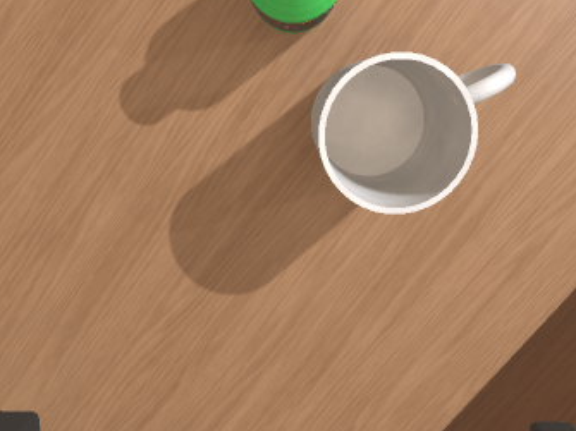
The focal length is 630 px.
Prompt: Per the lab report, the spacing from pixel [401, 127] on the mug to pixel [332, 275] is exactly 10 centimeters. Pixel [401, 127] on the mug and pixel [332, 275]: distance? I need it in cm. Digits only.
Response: 10

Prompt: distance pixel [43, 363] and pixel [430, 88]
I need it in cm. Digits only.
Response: 29.4

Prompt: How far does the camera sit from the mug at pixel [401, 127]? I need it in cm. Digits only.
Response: 37.5

